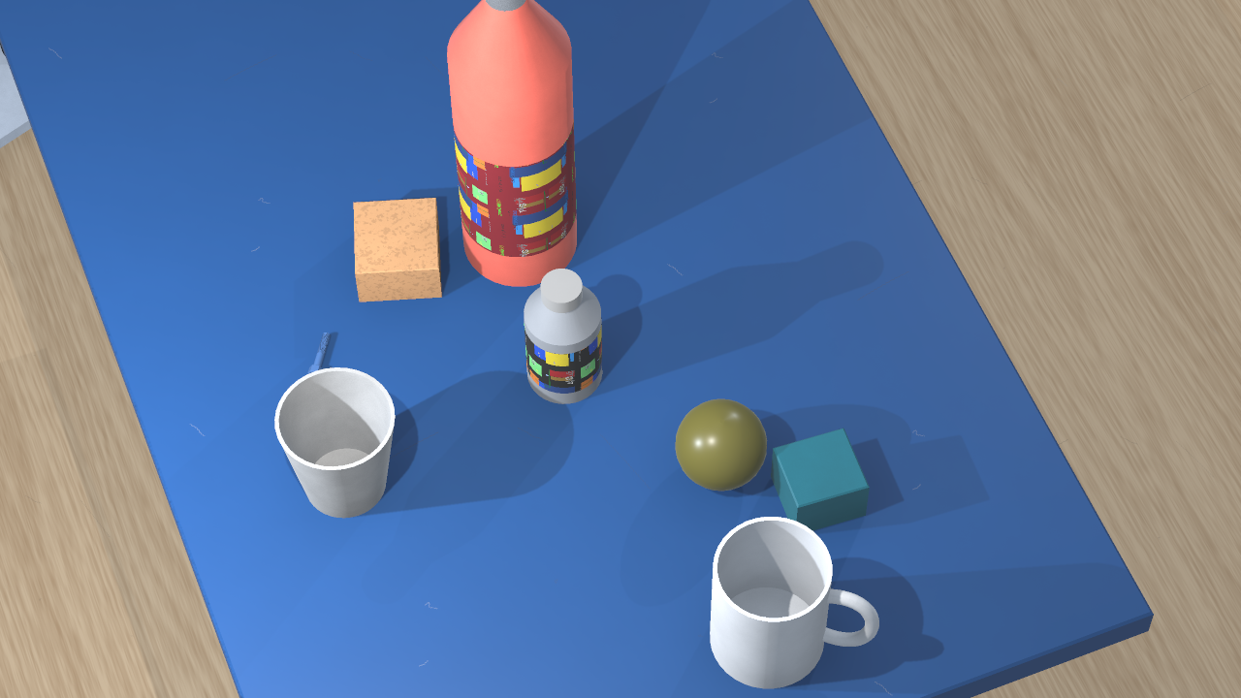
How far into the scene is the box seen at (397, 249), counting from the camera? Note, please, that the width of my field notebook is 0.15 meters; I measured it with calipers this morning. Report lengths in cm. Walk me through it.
True size ≈ 6.4 cm
Edges: (354, 252), (439, 247)
Size in the image = sqrt((439 - 354)^2 + (252 - 247)^2) = 85 px
Focal length ≈ 2920 px
Distance = focal length * true size / size in the image = 2920 * 6.4 / 85 = 219.9 cm
